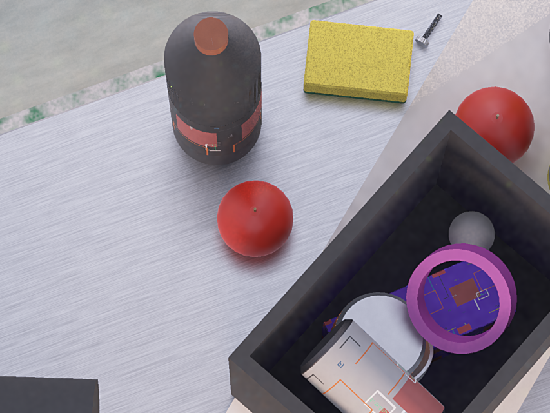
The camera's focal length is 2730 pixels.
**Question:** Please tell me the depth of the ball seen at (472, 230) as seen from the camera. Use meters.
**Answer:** About 2.52 metres.

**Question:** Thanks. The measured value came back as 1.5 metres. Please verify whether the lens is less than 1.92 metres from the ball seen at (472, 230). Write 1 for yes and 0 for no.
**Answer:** 1

